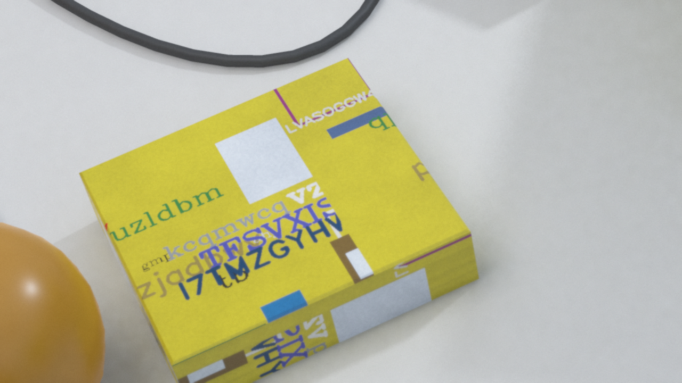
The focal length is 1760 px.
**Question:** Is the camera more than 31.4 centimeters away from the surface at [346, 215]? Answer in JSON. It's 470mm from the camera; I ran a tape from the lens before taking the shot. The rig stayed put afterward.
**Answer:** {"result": true}

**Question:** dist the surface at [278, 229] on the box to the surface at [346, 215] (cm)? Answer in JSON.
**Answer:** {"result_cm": 1.9}

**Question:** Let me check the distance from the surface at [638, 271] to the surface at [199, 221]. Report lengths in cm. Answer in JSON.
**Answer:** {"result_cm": 11.9}

